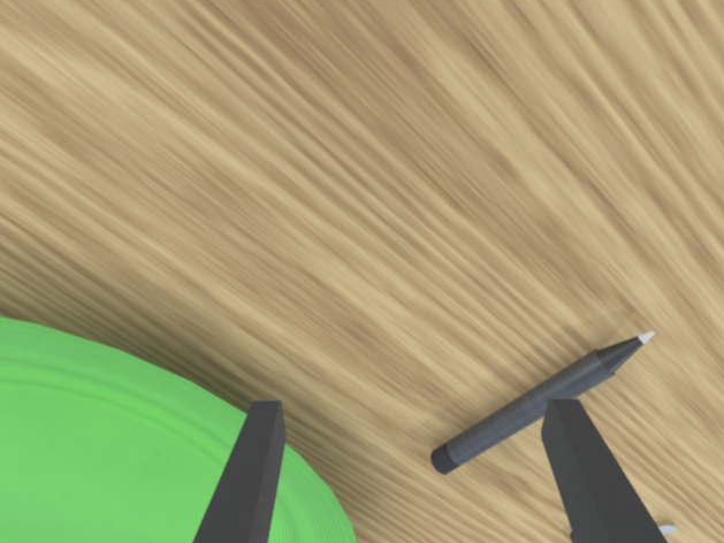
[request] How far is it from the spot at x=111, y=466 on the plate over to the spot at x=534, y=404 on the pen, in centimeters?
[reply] 16.2 centimetres
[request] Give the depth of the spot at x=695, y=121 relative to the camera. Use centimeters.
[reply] 11.6 centimetres
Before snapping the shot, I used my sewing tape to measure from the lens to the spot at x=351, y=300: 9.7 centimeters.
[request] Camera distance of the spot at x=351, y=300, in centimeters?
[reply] 9.7 centimetres
